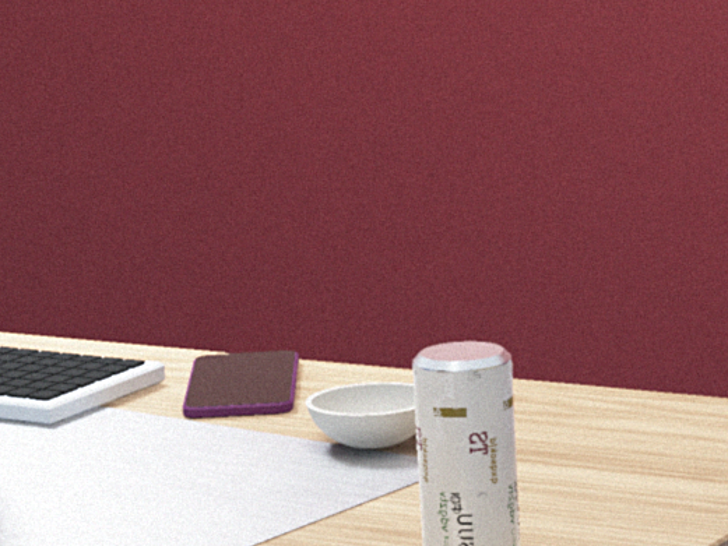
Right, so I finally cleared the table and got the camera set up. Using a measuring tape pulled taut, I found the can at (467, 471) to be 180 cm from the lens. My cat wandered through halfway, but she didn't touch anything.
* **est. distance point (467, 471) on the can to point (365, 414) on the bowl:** 32 cm
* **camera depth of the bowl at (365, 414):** 212 cm
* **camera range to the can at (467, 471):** 180 cm
